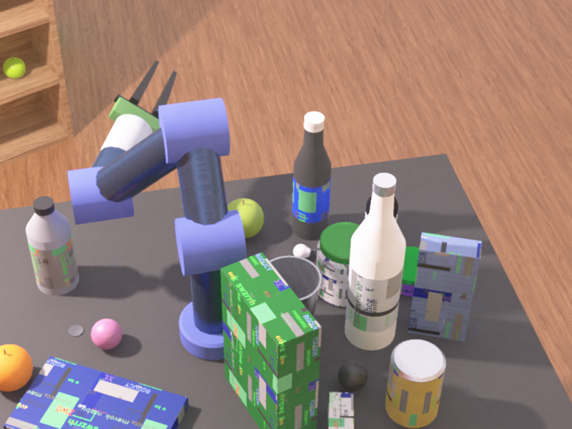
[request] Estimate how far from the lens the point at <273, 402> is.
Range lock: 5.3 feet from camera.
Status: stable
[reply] 5.3 feet.
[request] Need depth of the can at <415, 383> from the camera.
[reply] Around 5.4 feet.
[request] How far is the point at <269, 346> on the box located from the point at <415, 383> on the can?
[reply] Around 0.8 feet.
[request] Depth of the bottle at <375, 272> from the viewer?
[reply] Around 5.6 feet.
